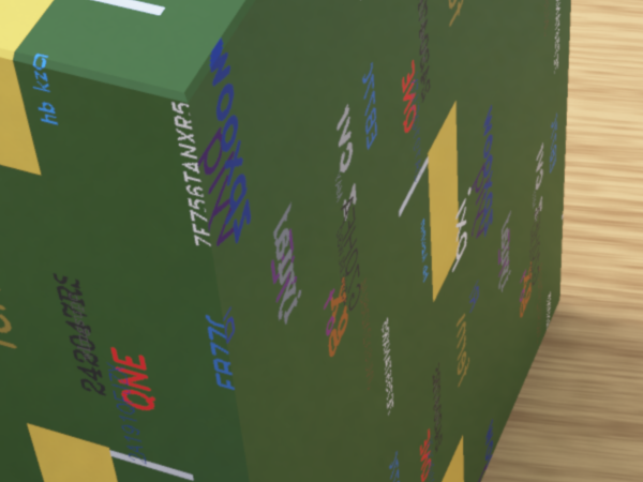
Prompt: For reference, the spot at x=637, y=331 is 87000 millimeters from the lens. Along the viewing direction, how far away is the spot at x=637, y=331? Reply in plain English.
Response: I think there's been a mix-up: it looks like 498 millimeters, not 87000 millimeters.

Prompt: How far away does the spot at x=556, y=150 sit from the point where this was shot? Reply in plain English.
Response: Somewhere near 456 millimeters.

